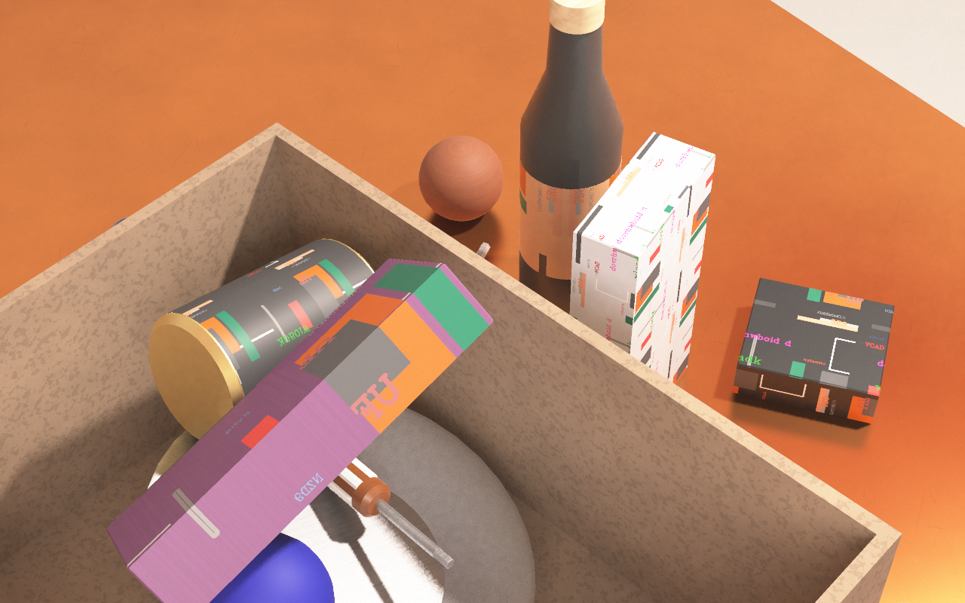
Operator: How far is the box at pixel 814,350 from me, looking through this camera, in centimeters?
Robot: 90.5 cm.
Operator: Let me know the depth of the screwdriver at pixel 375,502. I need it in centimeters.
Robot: 77.3 cm.
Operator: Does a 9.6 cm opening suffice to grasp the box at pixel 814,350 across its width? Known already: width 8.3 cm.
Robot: Yes.
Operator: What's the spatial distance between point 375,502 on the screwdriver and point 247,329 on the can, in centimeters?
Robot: 11.2 cm.
